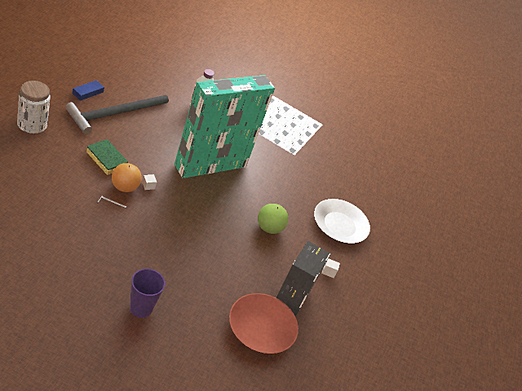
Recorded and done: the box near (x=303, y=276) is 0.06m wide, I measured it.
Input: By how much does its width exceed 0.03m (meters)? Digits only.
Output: 0.03
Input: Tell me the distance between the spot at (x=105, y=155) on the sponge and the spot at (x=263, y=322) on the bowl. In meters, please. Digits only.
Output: 0.58
